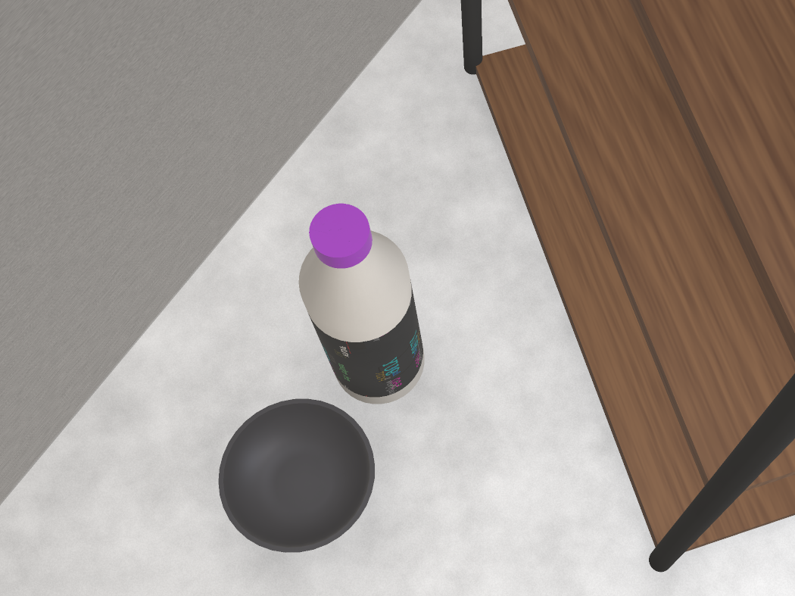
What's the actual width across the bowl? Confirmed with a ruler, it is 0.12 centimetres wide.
I think there's been a mix-up: it looks like 9.5 centimetres, not 0.12 centimetres.
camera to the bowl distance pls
It's 67.4 centimetres away.
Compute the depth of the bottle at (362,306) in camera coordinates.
56.2 centimetres or so.
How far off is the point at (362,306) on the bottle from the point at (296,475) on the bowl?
~16.6 centimetres
